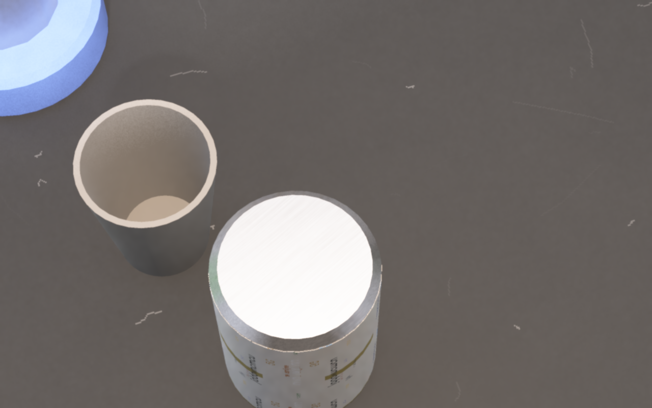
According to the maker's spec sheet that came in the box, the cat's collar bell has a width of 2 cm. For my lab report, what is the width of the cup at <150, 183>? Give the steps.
Distance ≈ 66.3 cm
Endpoints: (100, 223), (213, 142)
Size in pixels = √((213 − 100)² + (223 − 142)²) = 139 px
Focal length ≈ 1440 px
Physical size = distance × size in pixels ÷ focal length = 66.3 × 139 ÷ 1440 = 6.4 cm
